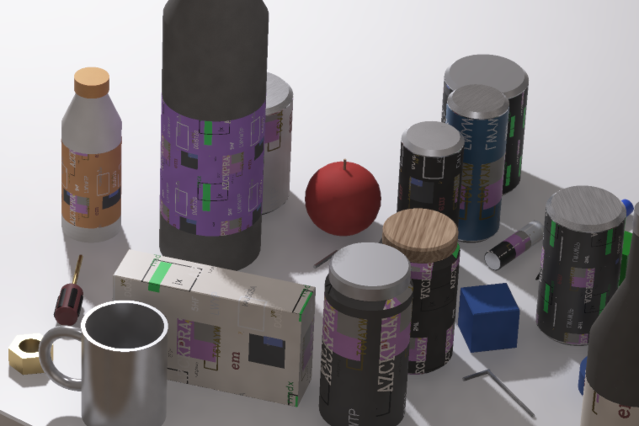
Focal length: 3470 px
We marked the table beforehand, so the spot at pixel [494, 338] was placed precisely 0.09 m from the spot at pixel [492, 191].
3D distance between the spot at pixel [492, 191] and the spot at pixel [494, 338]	0.09 m.
